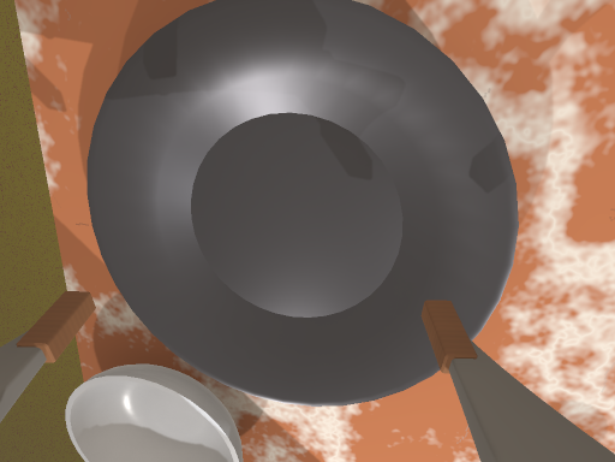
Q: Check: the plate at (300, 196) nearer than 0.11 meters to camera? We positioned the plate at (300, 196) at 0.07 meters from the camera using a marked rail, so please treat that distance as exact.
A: yes
